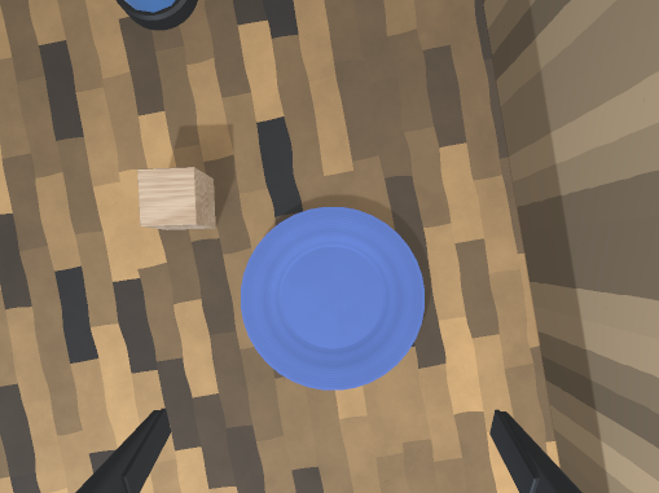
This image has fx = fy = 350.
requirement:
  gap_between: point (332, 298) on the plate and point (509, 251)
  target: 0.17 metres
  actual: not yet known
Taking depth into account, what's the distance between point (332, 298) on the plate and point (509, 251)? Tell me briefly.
The straight-line distance between point (332, 298) on the plate and point (509, 251) is 0.204 metres.

